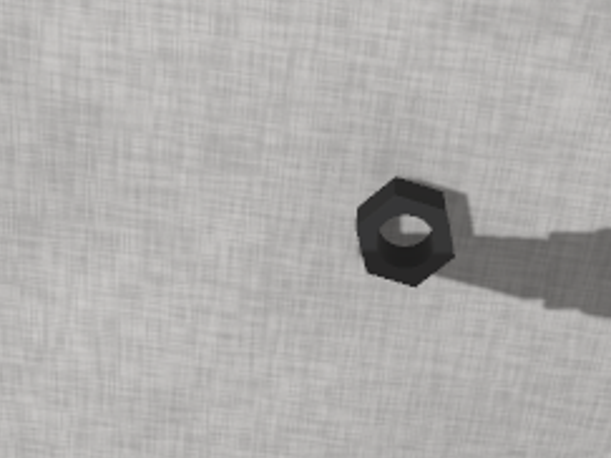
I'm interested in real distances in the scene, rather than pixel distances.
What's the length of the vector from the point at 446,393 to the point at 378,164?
Close to 83 mm.
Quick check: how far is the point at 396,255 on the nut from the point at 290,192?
The distance is about 36 mm.
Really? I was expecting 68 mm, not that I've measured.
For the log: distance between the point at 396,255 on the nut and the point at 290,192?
36 mm
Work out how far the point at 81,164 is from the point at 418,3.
About 108 mm, straight-line.
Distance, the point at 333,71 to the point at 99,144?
~71 mm
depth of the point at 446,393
Roughly 250 mm.
